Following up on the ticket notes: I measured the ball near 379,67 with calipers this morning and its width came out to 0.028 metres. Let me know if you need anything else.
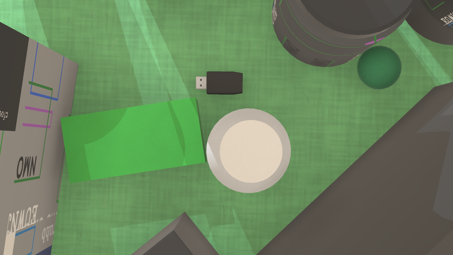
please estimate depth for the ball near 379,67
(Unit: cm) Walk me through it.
Real span: about 2.8 cm, as given
Edge pixels: (357, 67), (401, 67)
Span in the image = 401 - 357 = 44 px
Focal length: about 630 px
Distance from the camera = focal length * real span / span in the image = 630 * 2.8 / 44 = 40.1 cm
